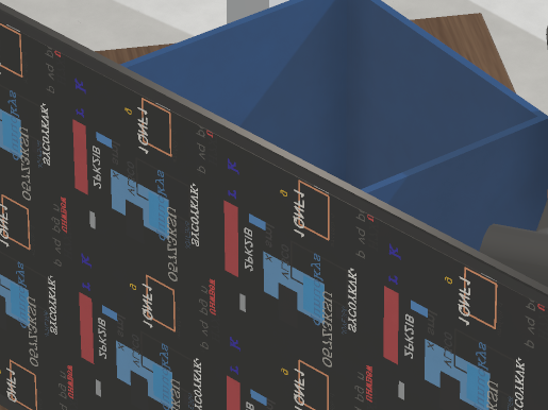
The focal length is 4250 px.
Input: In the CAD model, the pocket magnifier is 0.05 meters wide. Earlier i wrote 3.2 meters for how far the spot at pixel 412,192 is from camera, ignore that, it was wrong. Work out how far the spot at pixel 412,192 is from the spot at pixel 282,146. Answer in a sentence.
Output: Between the spot at pixel 412,192 and the spot at pixel 282,146, the distance is 0.29 meters.
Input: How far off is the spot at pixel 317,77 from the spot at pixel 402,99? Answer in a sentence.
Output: As the crow flies, the spot at pixel 402,99 to the spot at pixel 317,77 is 0.08 meters.
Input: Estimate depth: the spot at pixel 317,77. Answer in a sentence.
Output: The distance from the camera to the spot at pixel 317,77 is 3.47 meters.
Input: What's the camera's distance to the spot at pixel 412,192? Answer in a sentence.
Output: The range from the camera to the spot at pixel 412,192 is 3.22 meters.
